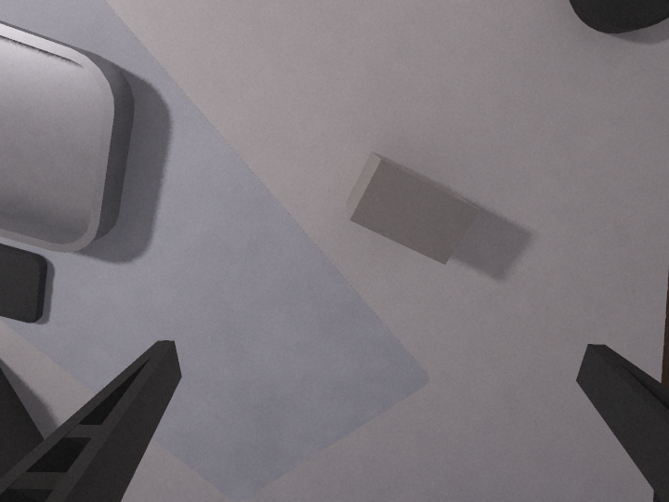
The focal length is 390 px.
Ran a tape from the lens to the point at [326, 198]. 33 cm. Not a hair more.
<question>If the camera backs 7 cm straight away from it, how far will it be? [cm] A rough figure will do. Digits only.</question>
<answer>40</answer>
